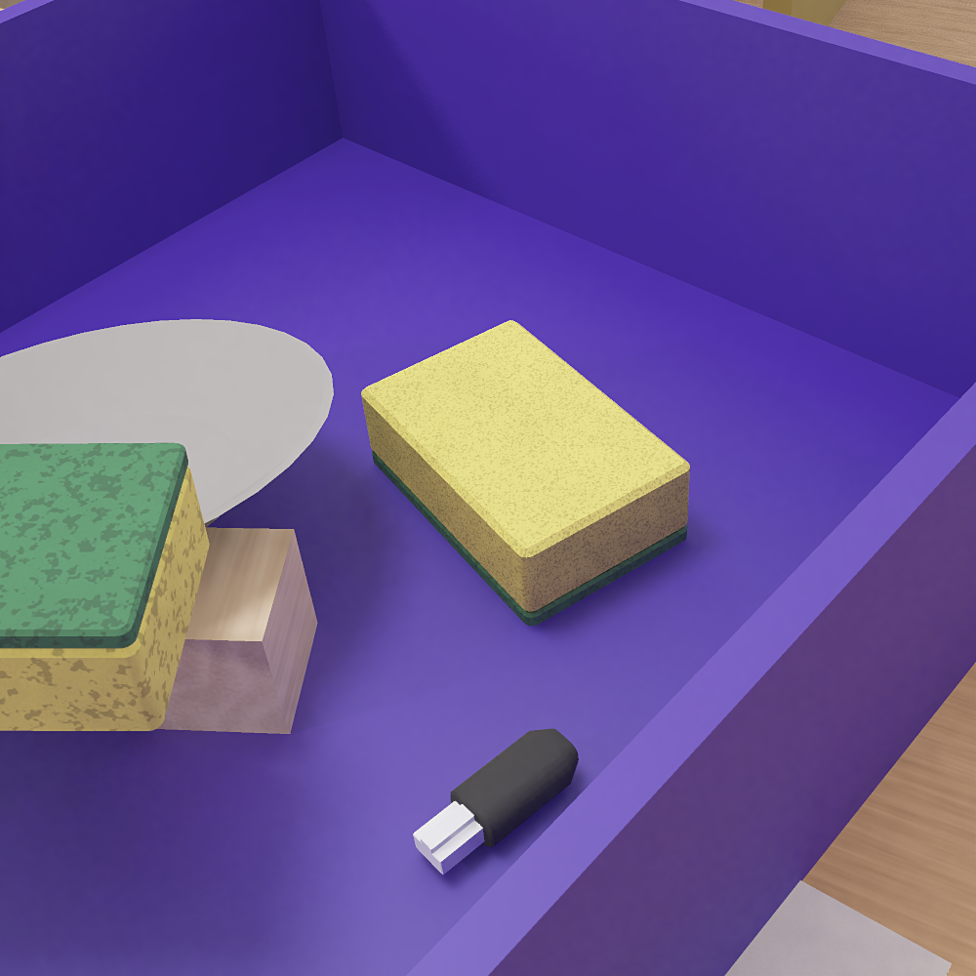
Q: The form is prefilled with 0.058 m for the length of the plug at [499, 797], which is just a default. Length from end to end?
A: 0.051 m.
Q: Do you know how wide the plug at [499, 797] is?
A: 0.018 m.
